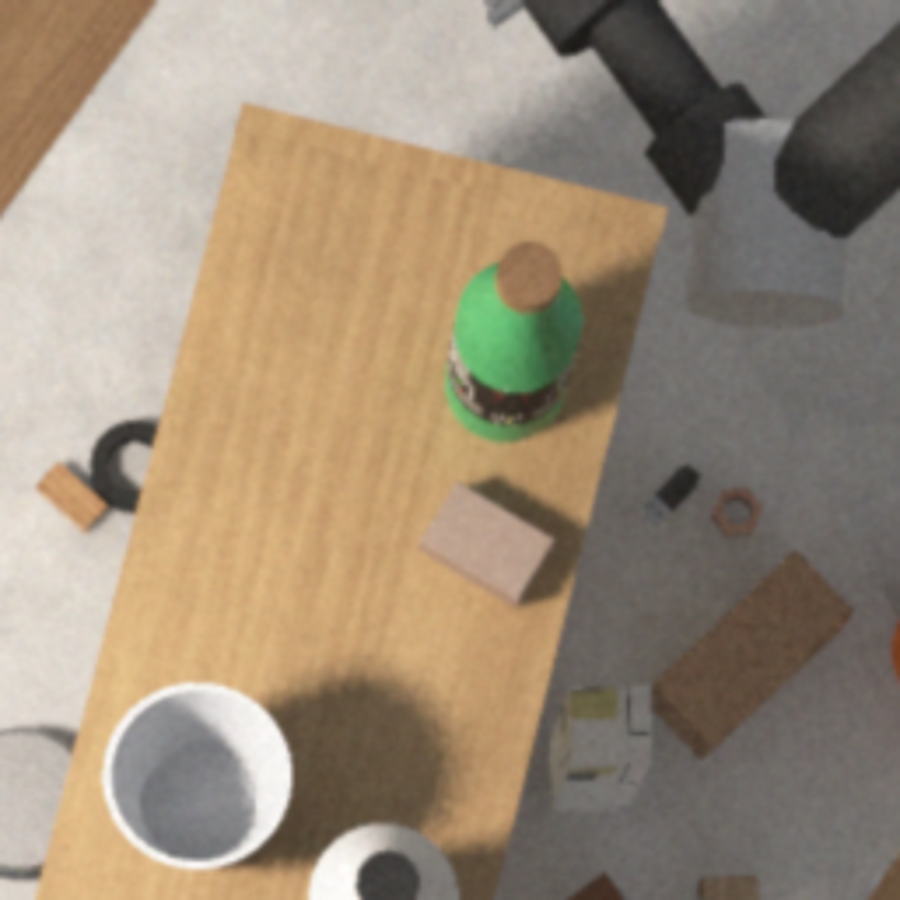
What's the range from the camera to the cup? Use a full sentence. The z-distance from the camera to the cup is 291 centimetres.
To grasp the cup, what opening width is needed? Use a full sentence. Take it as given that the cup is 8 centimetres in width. The true width of the cup is 8 centimetres.
